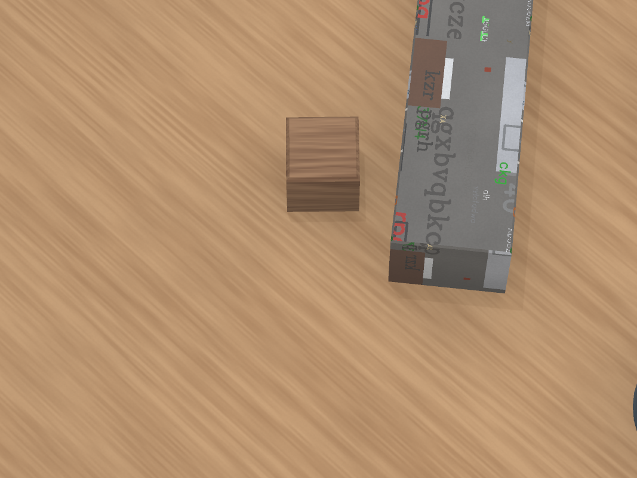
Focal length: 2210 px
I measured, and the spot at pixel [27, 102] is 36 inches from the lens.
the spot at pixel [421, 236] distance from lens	33.3 inches
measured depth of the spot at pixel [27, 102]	36 inches
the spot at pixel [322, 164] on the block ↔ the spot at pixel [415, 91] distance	1.8 inches
